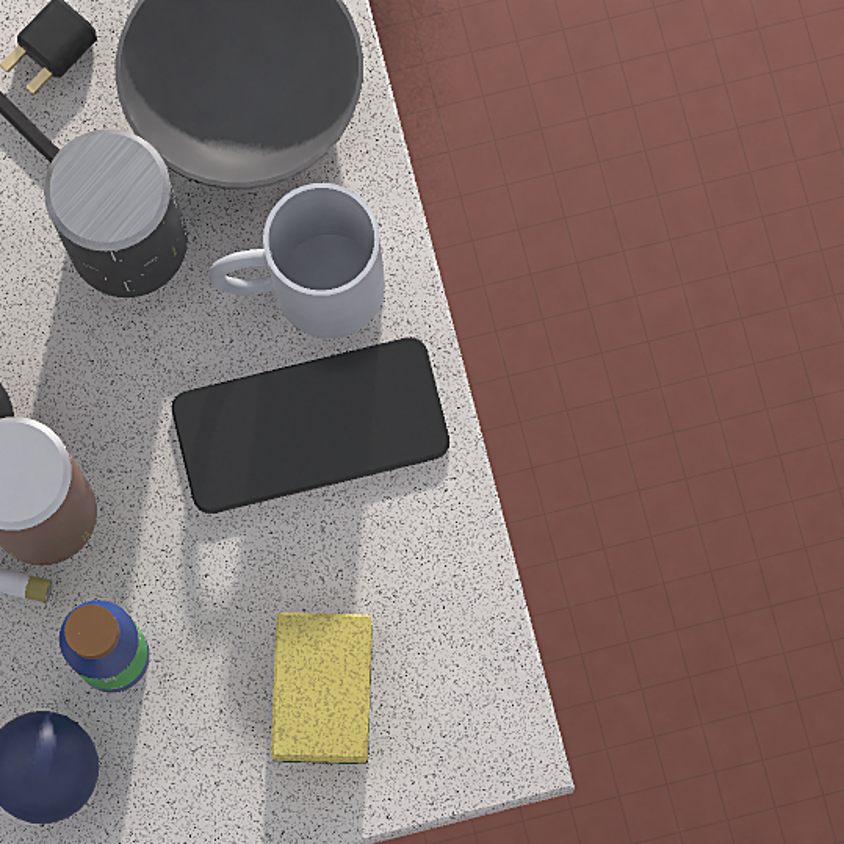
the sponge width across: 0.06 m
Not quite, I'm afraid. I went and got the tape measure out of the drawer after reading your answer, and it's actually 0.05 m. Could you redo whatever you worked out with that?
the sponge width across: 0.05 m
